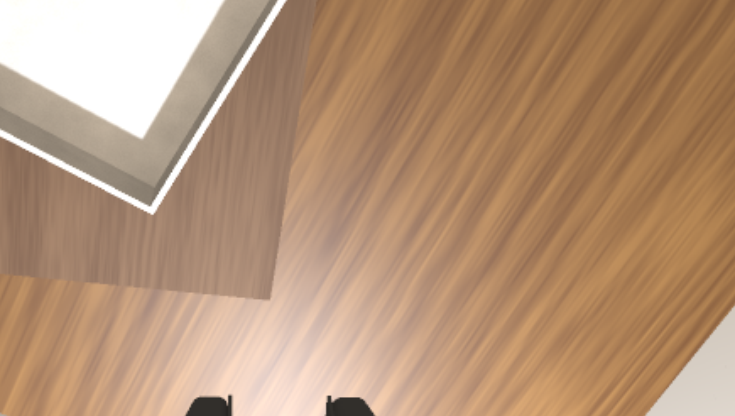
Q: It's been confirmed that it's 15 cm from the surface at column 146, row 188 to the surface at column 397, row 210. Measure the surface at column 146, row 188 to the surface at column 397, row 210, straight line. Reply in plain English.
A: Straight line: 15 cm.
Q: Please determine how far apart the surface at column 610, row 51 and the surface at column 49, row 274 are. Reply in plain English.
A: It comes to 35.2 cm.
